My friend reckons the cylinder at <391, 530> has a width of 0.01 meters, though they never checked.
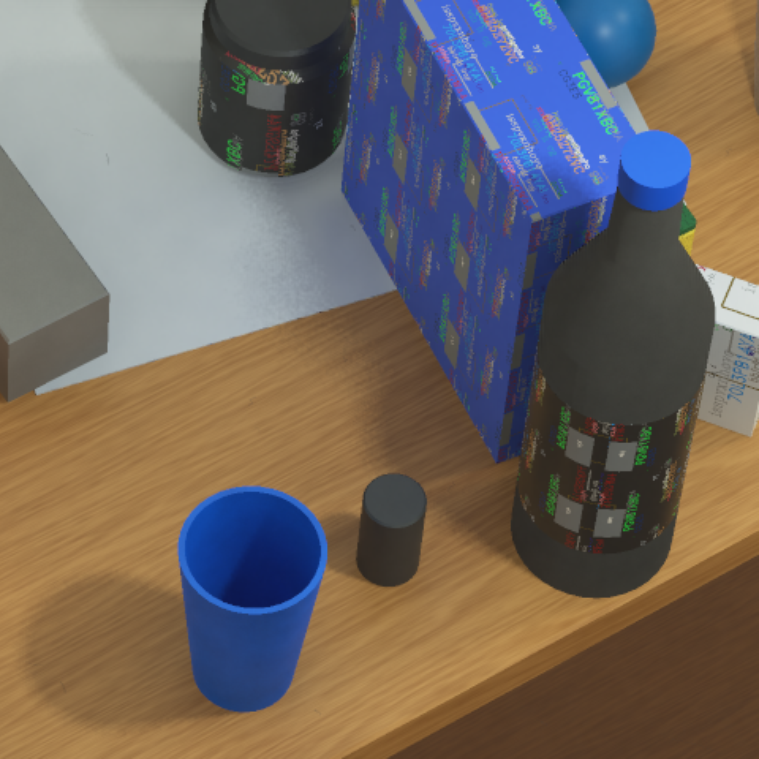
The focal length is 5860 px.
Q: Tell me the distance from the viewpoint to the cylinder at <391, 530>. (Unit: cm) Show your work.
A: Real span ≈ 2.8 cm
Edges: (359, 526), (420, 533)
Span in the image = √((420 - 359)² + (533 - 526)²) = 61 px
Depth = focal length × real span / span in the image = 5860 × 2.8 / 61 = 269.0 cm
